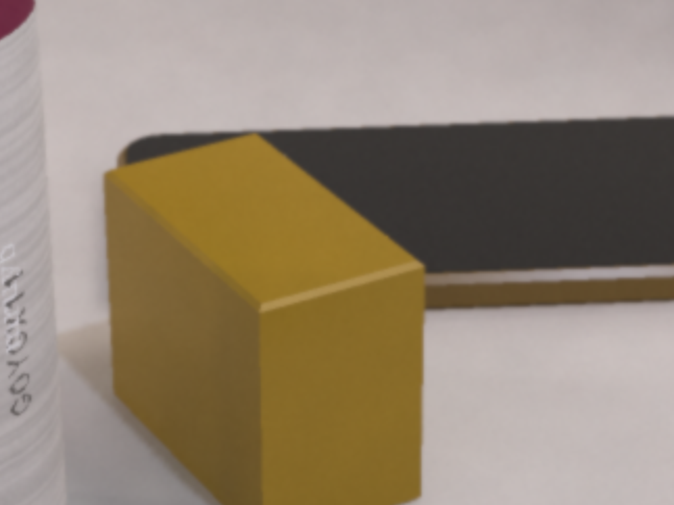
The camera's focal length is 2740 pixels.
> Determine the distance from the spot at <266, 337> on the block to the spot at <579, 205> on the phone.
134 millimetres
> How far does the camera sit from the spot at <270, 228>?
472 millimetres
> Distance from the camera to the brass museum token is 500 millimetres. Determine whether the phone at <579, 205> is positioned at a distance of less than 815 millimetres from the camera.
Yes
